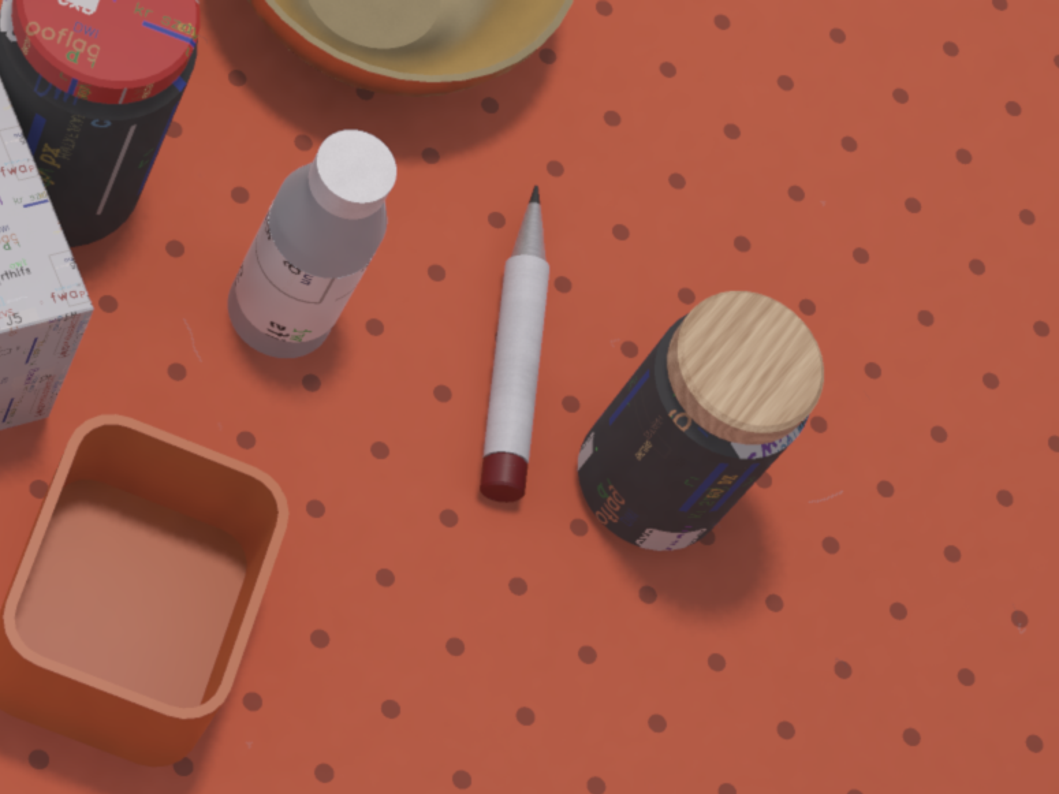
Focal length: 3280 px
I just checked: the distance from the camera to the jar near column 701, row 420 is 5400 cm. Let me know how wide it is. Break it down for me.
5400 cm can't be right, so I'll go by the picture.
Distance from the camera ≈ 123.3 cm
Opposite edges: (640, 365), (760, 475)
Apparent size = √((760 - 640)² + (475 - 365)²) = 163 px
Physical size = distance from the camera · apparent size / focal length = 123.3 · 163 / 3280 = 6.1 cm
